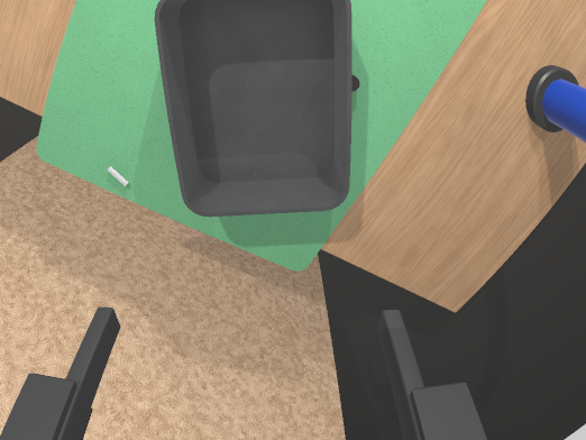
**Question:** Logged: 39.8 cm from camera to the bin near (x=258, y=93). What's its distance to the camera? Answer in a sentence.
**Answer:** You said it's 39.8 cm.

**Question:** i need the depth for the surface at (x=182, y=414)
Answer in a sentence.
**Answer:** The depth is 56.5 cm.

